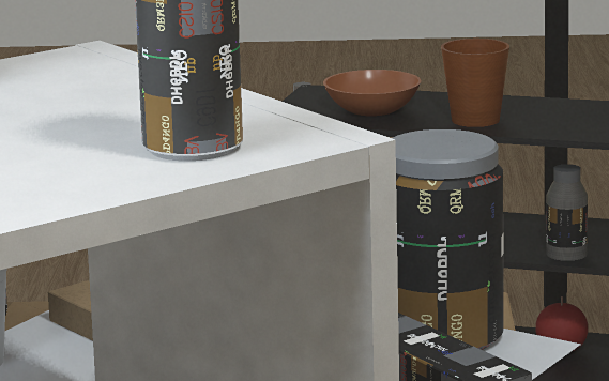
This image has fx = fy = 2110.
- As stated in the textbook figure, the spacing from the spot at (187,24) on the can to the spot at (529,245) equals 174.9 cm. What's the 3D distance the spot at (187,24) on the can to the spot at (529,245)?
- 174.9 cm
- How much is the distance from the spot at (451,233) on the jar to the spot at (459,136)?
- approx. 10.4 cm
